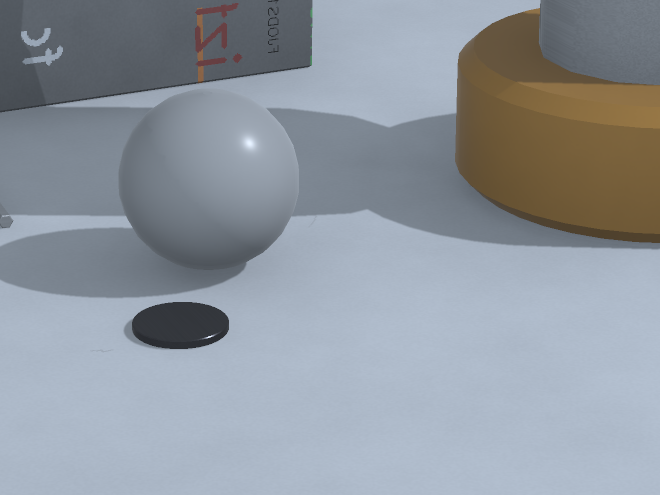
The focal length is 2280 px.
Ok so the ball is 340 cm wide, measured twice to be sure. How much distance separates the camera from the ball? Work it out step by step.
340 cm can't be right, so I'll go by the picture.
True size ≈ 4.2 cm
Edges: (118, 179), (298, 179)
Size in the image = 298 - 118 = 180 px
Distance = focal length × true size / size in the image = 2280 × 4.2 / 180 = 53.2 cm
